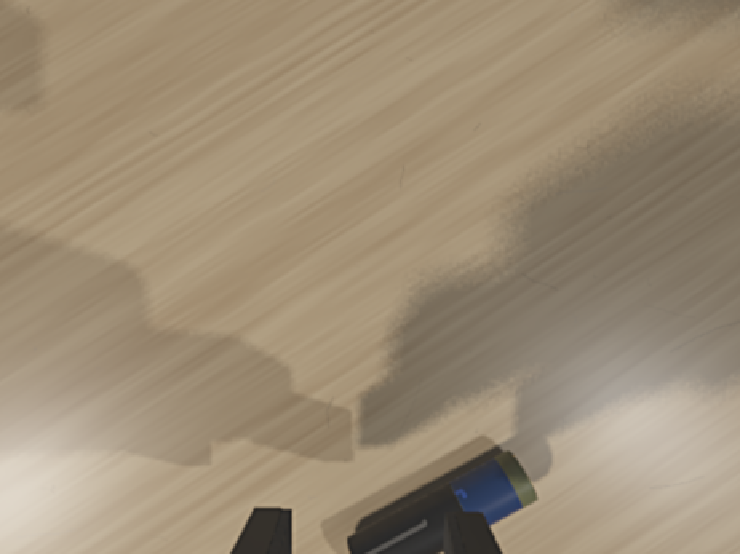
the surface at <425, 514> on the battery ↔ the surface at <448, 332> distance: 48 mm
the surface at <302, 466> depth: 154 mm
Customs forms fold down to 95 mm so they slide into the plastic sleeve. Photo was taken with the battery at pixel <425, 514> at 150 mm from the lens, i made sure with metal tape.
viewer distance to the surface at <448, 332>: 163 mm
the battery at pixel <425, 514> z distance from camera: 150 mm
